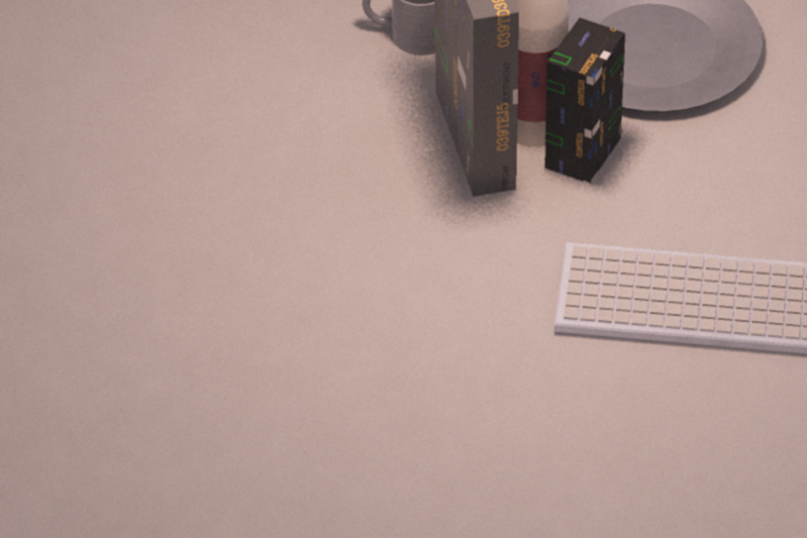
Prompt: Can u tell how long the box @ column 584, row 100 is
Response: 19 centimetres.

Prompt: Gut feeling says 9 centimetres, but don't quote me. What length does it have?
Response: 19 centimetres.

